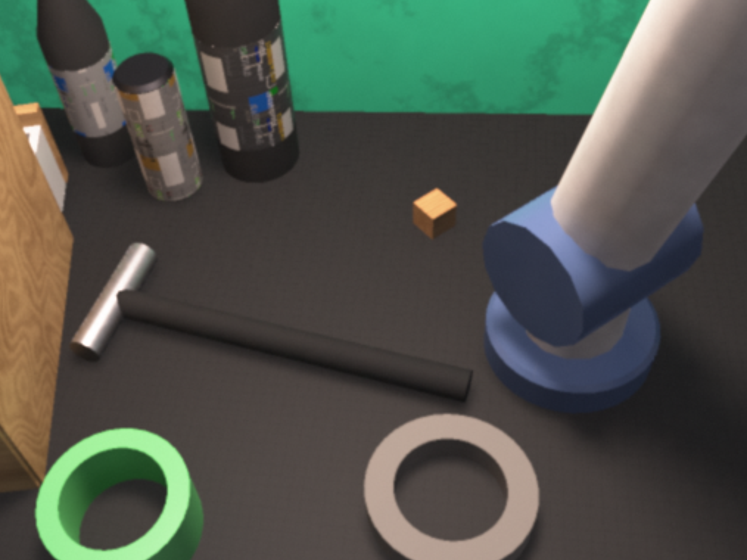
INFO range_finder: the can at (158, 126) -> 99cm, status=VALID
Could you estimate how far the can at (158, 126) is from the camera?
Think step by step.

Distance = 99.0 cm (given)
No estimate is needed, so the answer is 99.0 cm.
